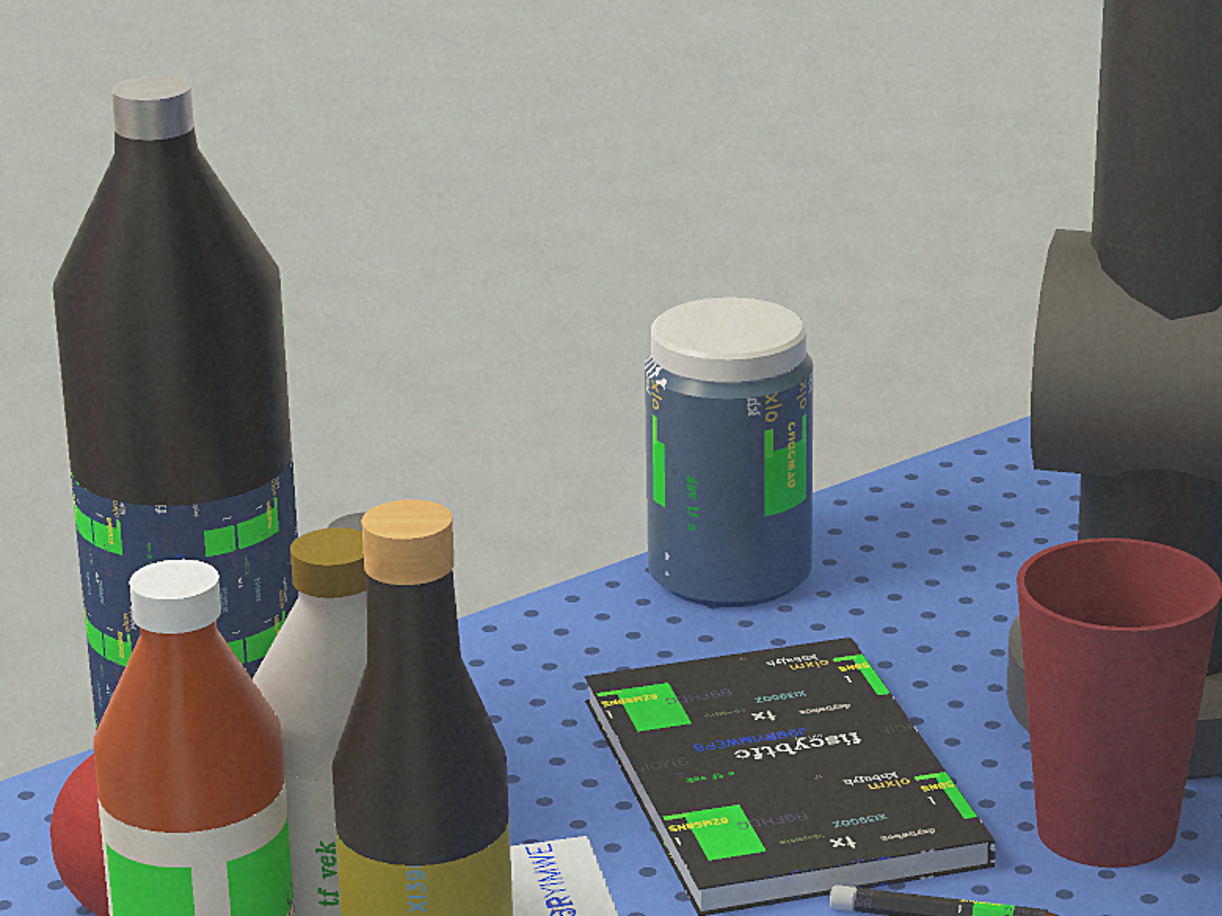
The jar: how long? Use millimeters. 143 mm
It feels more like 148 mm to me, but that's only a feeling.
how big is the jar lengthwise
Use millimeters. 143 mm
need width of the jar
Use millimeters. 76 mm
